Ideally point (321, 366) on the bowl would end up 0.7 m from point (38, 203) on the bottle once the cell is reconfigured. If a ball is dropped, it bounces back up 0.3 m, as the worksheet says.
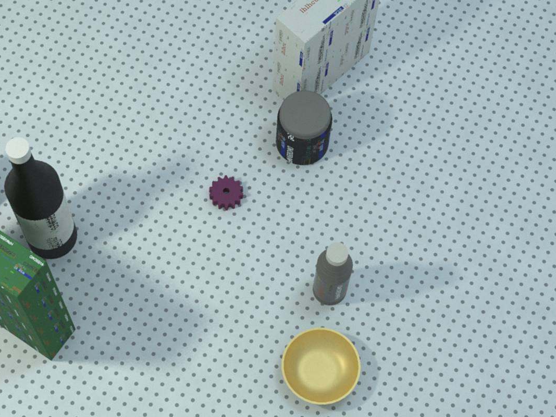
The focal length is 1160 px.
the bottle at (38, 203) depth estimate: 1.6 m.
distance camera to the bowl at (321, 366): 1.7 m.
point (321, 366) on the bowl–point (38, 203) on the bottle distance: 0.5 m.
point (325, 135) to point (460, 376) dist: 0.4 m.
